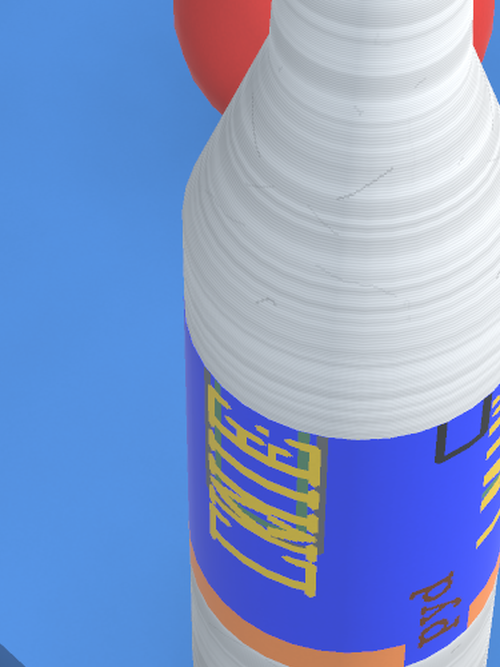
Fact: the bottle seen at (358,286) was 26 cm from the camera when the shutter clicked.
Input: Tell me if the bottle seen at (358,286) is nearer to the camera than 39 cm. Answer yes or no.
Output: yes
